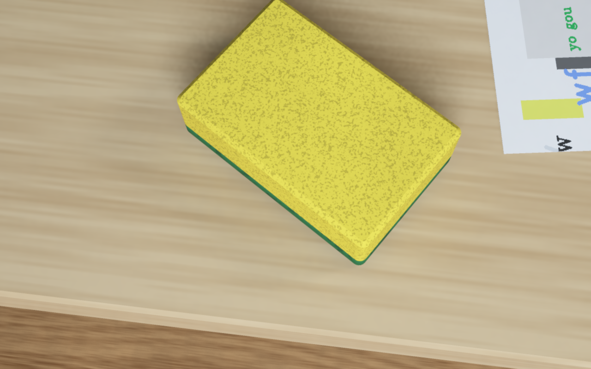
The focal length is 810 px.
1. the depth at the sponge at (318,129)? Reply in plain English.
Roughly 318 millimetres from the viewpoint.
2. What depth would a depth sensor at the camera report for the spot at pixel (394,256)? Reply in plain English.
The spot at pixel (394,256) sits about 332 millimetres away.
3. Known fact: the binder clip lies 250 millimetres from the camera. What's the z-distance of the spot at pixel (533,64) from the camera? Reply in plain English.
Roughly 360 millimetres from the viewpoint.
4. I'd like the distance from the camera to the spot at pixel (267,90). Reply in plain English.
324 millimetres, roughly.
